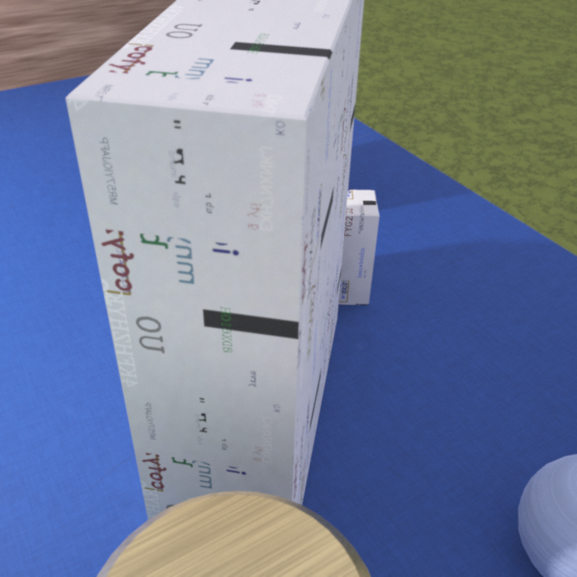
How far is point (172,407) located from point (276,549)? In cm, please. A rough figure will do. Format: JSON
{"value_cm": 7}

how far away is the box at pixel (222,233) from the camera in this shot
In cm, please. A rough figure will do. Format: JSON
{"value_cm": 18}

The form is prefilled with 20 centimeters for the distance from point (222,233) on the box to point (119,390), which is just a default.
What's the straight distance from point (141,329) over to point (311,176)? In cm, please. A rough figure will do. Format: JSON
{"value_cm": 7}

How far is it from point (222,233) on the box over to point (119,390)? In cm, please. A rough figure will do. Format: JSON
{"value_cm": 21}

